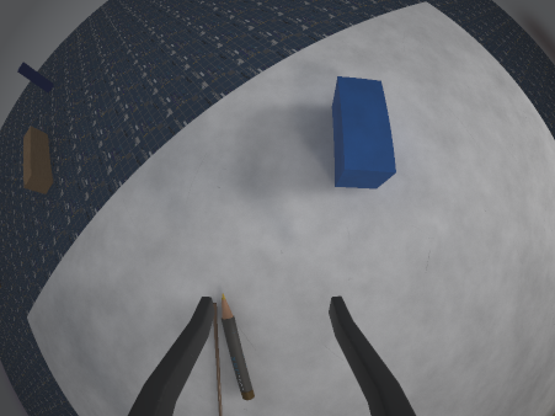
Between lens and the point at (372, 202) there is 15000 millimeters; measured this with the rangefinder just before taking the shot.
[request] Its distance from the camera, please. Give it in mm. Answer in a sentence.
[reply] 15000 millimeters can't be right. It looks like about 216 millimeters.
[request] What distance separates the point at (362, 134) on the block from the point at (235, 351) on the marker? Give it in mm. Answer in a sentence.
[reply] The distance is about 227 millimeters.
